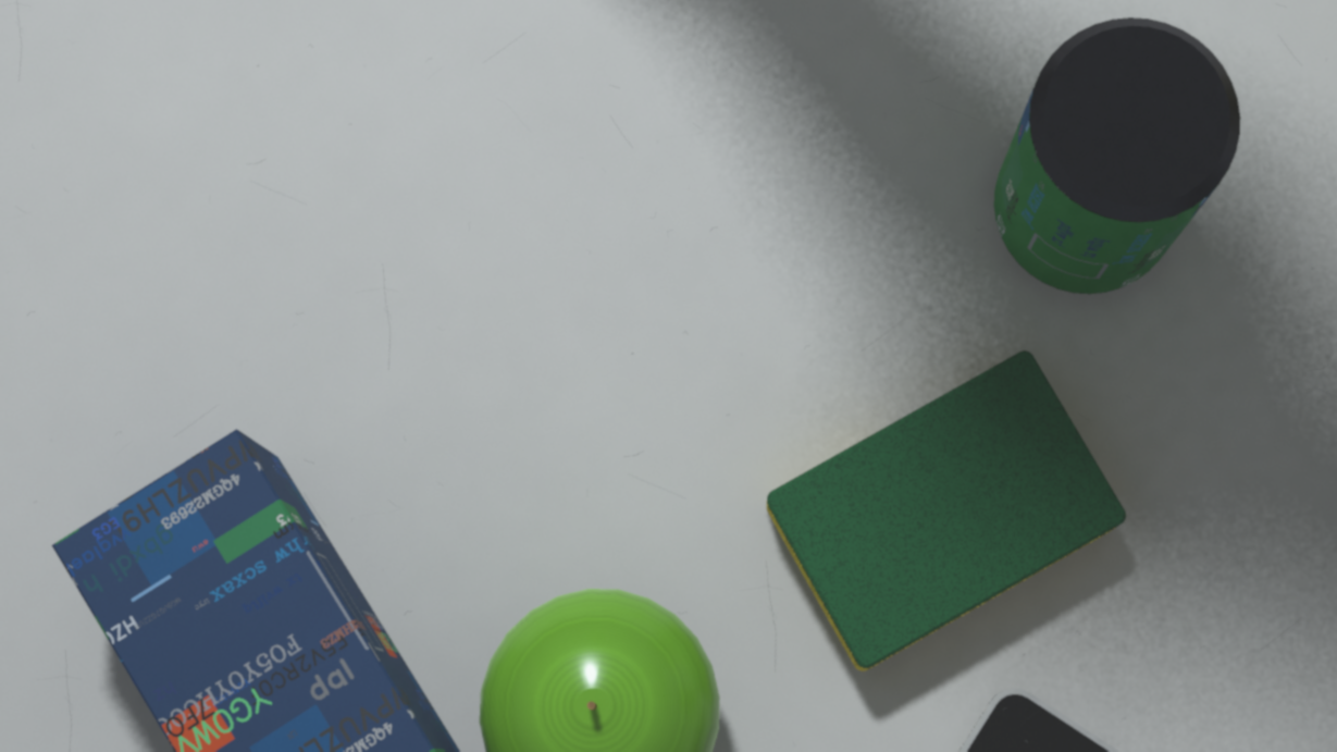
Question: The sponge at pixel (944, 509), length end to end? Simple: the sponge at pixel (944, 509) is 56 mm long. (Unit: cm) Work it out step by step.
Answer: Actual size ~ 5.6 cm (given)
Answer: 5.6 cm
